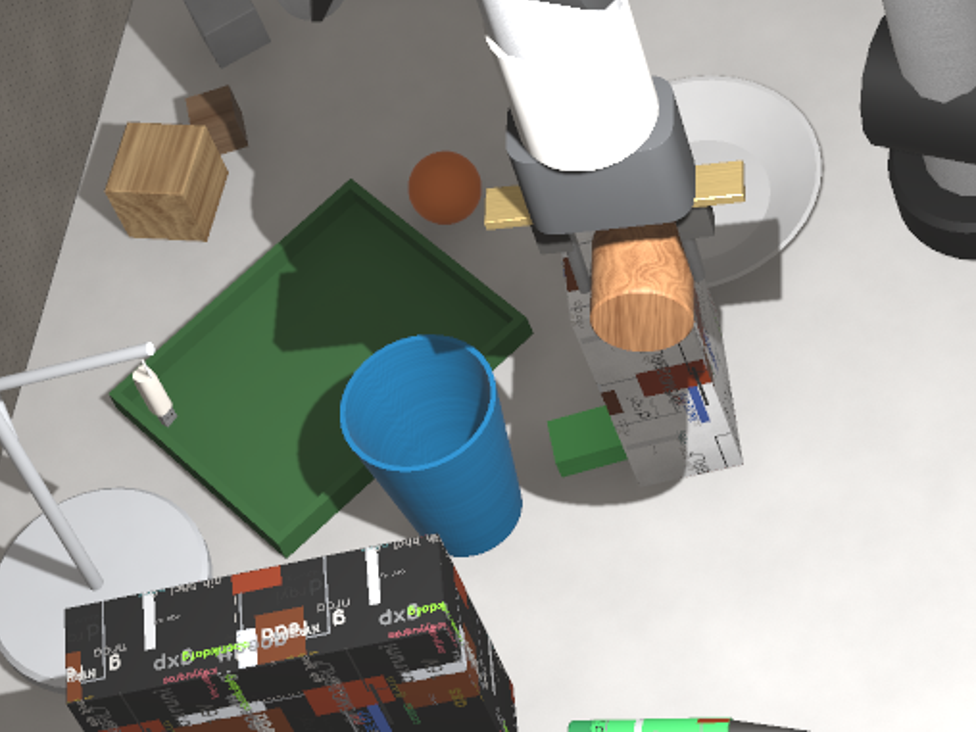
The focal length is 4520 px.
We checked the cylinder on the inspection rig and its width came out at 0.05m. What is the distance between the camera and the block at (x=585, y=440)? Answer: 2.65m
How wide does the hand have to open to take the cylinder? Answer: 0.05m
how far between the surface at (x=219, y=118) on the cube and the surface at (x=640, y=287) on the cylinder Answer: 0.69m
